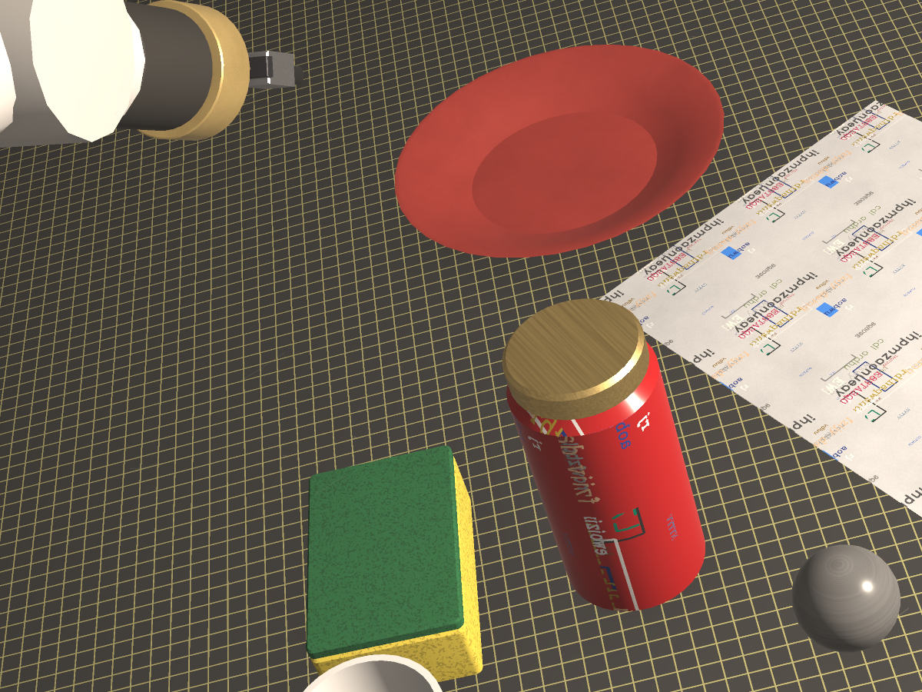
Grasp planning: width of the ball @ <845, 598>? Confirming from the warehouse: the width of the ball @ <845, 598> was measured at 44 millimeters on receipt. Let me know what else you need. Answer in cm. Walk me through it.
Real size ~ 4.4 cm (as stated)
So the width is 4.4 cm.
